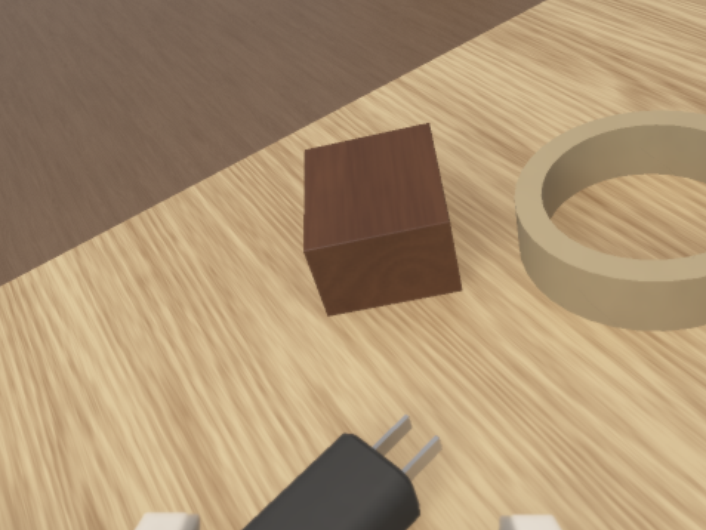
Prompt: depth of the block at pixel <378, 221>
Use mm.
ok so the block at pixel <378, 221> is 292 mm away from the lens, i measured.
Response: 292 mm

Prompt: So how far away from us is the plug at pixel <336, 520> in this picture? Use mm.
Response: 216 mm

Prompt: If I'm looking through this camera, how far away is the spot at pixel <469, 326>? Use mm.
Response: 293 mm

